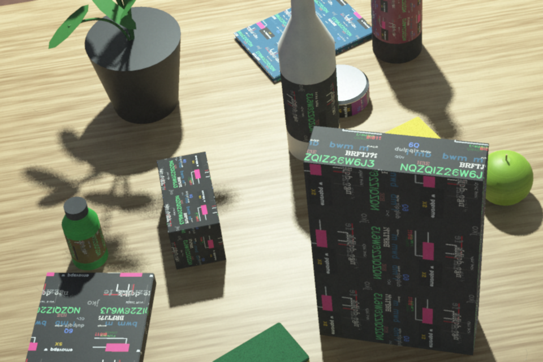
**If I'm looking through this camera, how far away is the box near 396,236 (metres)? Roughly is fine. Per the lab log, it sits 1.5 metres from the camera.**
It's 1.5 metres away.

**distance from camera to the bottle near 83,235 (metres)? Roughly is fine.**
Depth: 1.7 metres.

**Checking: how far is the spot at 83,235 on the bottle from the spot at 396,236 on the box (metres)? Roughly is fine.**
Straight line: 0.5 metres.

